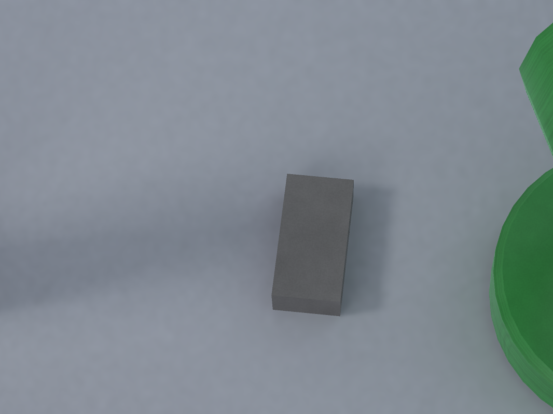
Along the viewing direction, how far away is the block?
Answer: Close to 0.872 m.
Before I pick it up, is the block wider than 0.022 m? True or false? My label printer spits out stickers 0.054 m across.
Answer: True
